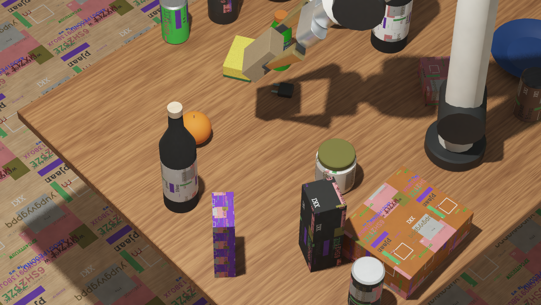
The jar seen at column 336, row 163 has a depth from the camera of 2.56 meters.
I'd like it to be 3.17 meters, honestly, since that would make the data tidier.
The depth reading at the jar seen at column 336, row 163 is 2.56 meters.
